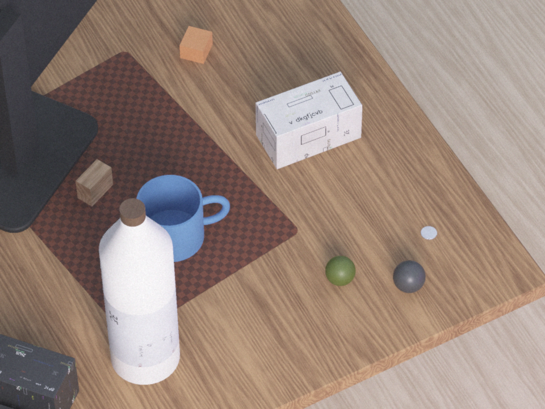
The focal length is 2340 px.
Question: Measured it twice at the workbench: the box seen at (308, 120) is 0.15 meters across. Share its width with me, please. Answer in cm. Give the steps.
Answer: True size = 15.0 cm (as stated)
Answer: 15.0 cm
